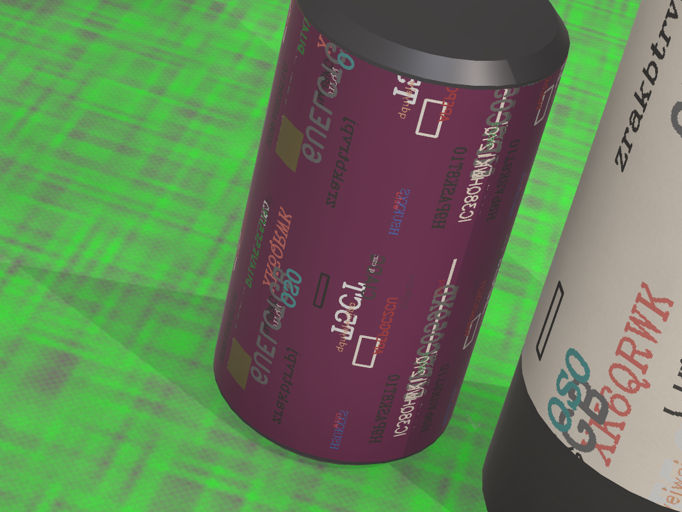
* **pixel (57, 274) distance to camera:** 50 cm.
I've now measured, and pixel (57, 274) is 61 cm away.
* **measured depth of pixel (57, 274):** 61 cm.
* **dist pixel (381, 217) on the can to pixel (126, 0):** 31 cm.
